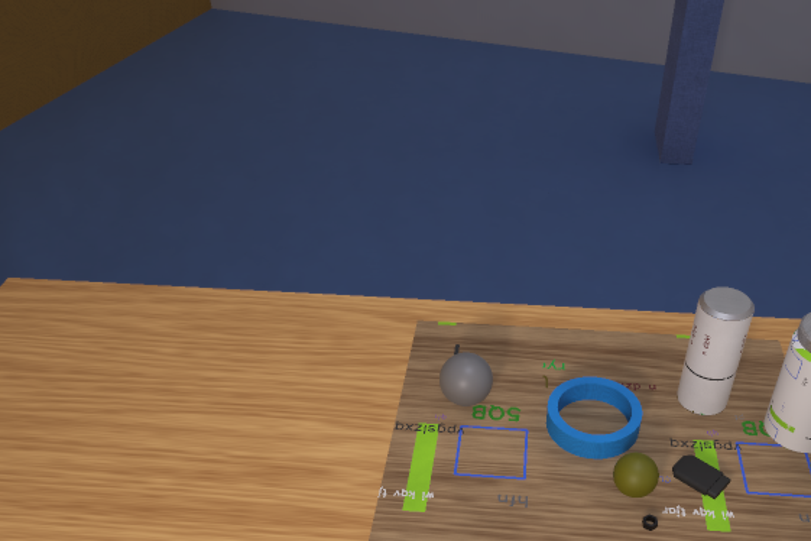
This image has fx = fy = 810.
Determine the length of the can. 13.8cm
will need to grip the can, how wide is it 5cm
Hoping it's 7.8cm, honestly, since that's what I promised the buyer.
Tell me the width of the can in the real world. 5cm
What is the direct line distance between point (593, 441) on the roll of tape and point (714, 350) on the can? 14.9cm
